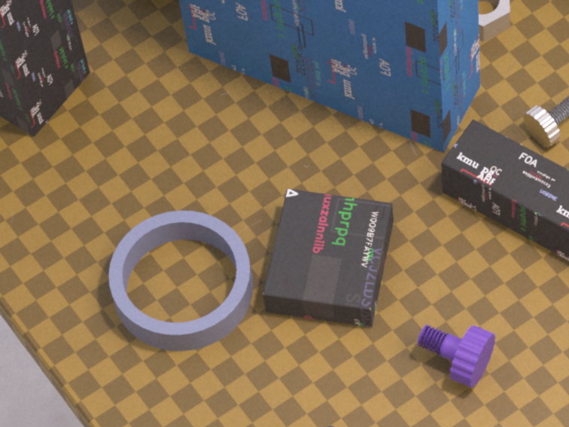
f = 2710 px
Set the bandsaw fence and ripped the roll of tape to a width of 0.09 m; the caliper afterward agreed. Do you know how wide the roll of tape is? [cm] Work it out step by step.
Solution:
Actual size = 9.0 cm (given)
There's nothing to calculate: the width is 9.0 cm.
